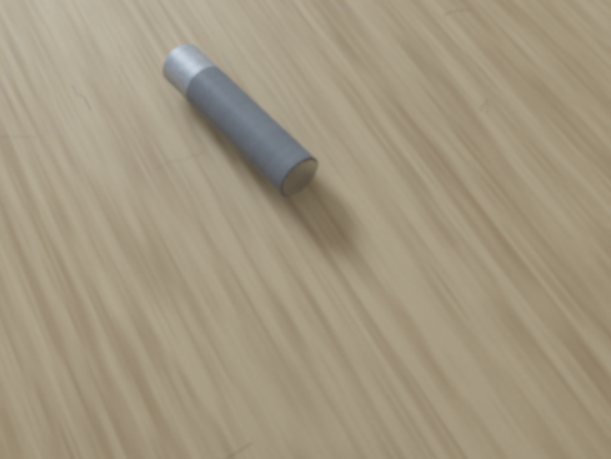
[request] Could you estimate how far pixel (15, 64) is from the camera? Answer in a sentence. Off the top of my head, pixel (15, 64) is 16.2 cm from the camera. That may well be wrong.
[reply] Pixel (15, 64) is at a depth of 20.2 cm.
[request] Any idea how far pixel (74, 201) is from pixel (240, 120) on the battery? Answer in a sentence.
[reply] Pixel (240, 120) on the battery and pixel (74, 201) are 4.4 cm apart.
